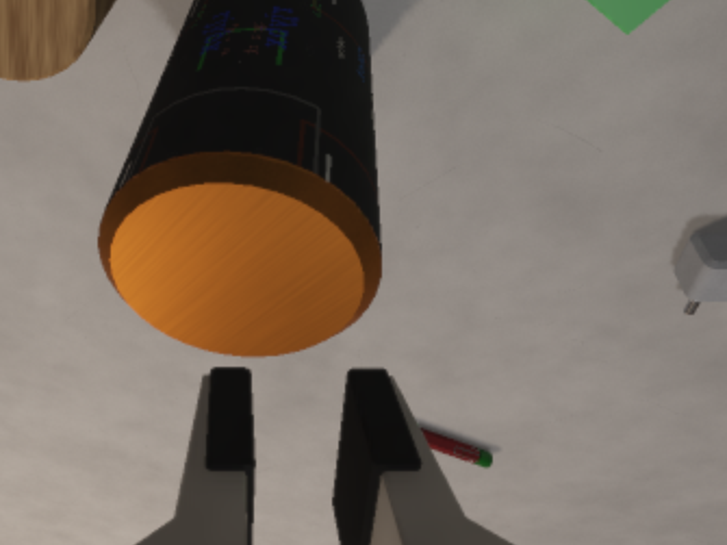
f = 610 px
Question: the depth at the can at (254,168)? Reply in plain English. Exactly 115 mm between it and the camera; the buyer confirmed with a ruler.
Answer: The camera sees the can at (254,168) at a depth of 115 mm.

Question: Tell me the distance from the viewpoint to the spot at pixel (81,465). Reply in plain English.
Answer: The distance between the lens and the spot at pixel (81,465) is 478 mm.

